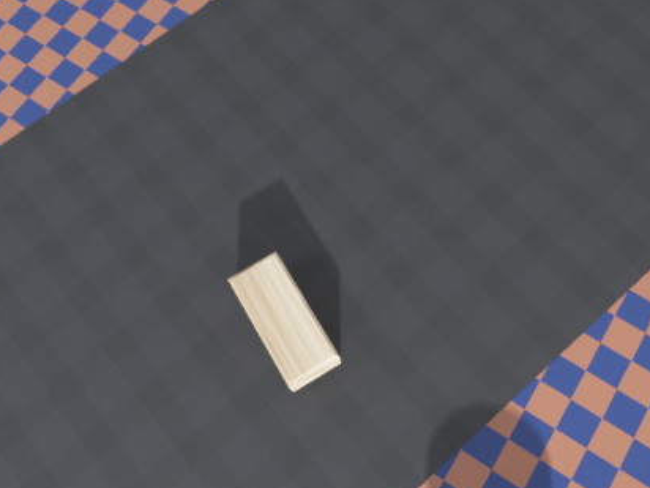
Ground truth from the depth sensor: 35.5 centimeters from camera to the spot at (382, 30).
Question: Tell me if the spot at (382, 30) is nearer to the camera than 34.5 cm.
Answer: No.

